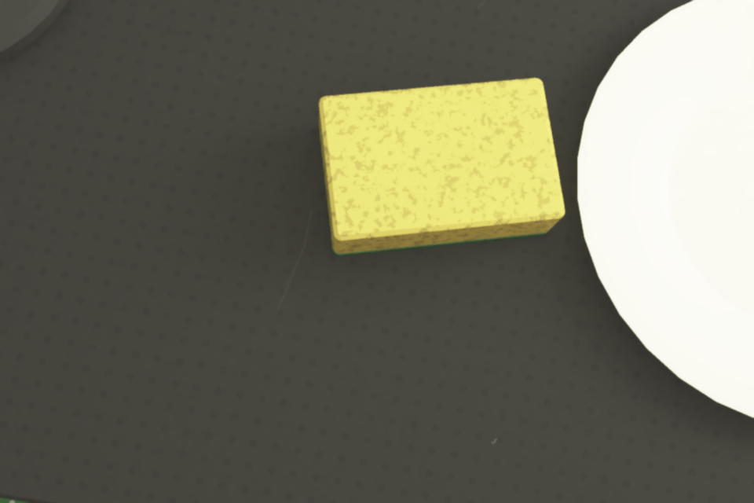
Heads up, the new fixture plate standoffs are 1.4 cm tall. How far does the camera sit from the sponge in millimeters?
427 millimetres, roughly.
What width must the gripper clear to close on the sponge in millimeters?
I'd put it at 77 millimetres.
